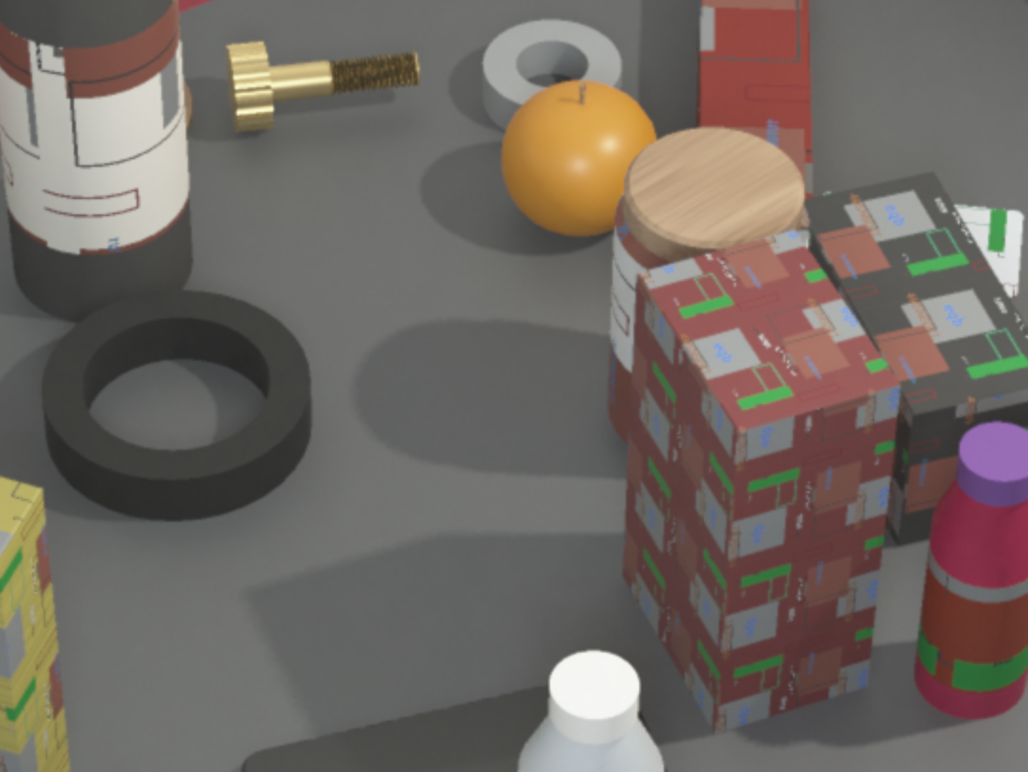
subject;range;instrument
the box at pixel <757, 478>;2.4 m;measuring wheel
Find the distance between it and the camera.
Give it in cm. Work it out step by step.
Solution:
Depth = 240.0 cm, as given
There's nothing to calculate: the depth is 240.0 cm.
